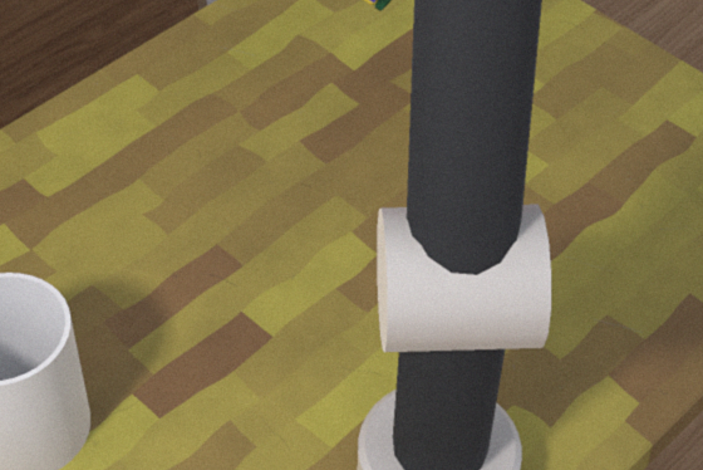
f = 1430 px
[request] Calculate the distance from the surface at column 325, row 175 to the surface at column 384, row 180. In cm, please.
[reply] 4.2 cm
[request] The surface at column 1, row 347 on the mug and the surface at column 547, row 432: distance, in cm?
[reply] 33.9 cm
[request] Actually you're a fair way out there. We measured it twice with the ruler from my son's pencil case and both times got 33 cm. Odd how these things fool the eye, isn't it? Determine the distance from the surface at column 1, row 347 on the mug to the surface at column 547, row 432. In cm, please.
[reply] 33 cm
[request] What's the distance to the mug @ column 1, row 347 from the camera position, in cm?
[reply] 85.3 cm
